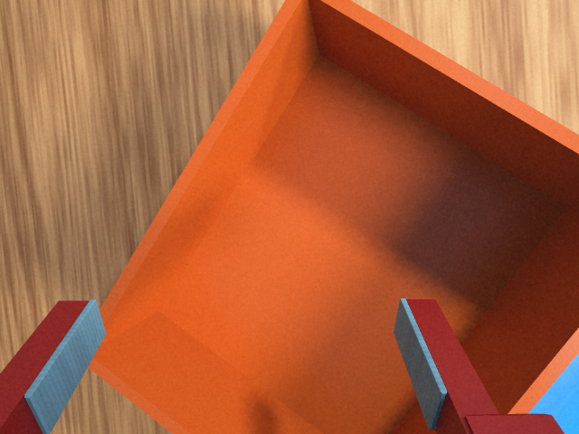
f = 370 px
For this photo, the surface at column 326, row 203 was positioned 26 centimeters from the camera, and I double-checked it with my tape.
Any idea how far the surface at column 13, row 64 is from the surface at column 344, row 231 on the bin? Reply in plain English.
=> A straight line from the surface at column 344, row 231 on the bin to the surface at column 13, row 64 would be 30 centimeters long.
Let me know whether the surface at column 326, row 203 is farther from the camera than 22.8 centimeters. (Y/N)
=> Y
